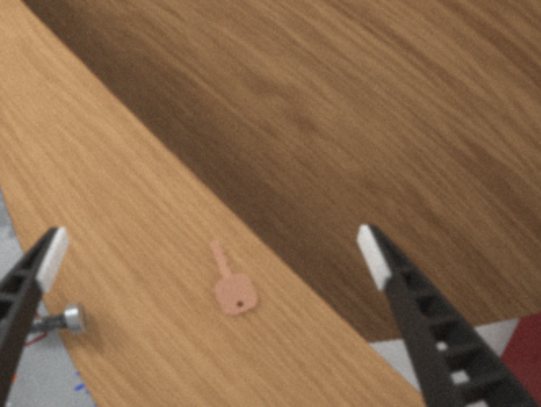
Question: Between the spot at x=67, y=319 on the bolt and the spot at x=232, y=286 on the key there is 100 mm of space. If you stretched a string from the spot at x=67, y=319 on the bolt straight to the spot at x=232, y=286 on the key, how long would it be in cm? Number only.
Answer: 10

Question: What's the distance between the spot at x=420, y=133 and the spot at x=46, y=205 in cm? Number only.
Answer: 32.3

